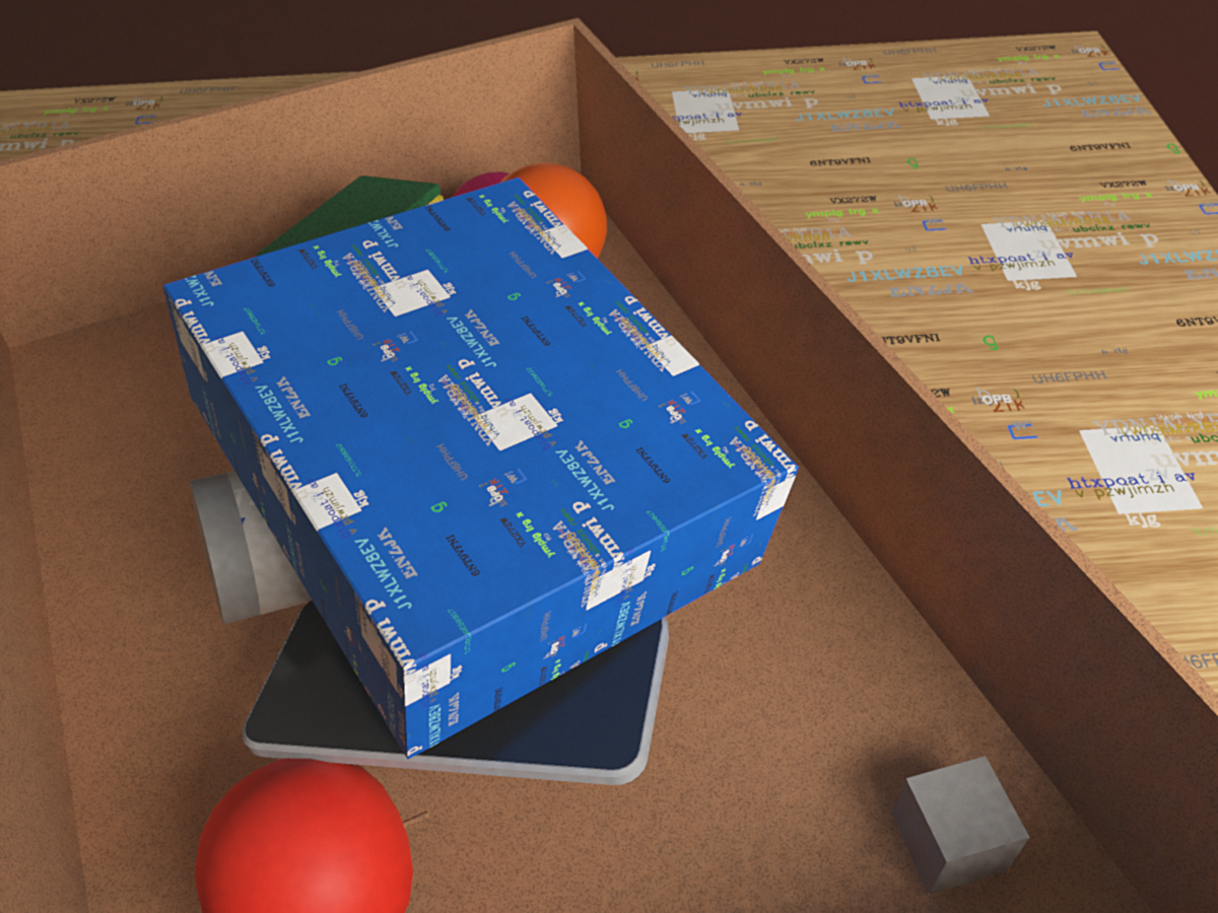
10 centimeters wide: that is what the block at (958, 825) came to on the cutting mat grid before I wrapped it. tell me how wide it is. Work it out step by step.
Real size ≈ 10.0 cm (as stated)
Answer: 10.0 cm
